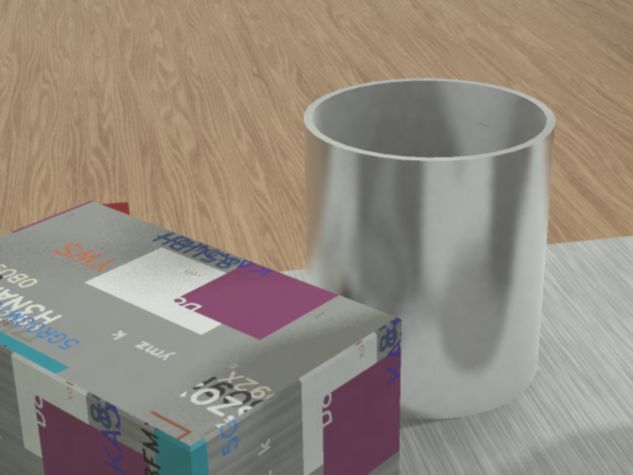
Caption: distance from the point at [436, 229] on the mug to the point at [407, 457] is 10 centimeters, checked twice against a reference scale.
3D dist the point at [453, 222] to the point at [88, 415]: 20.8 centimeters
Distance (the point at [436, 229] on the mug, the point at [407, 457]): 10 centimeters
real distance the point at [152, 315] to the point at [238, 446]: 6.7 centimeters
